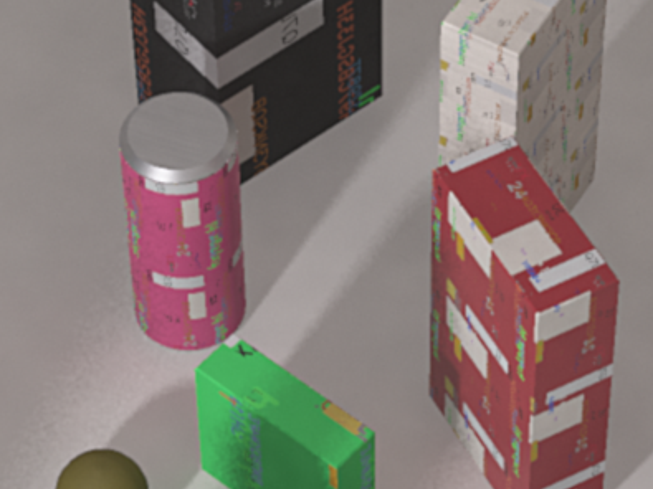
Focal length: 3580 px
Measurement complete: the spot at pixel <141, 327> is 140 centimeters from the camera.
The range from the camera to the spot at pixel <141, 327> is 140 centimeters.
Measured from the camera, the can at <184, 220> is 133 centimeters away.
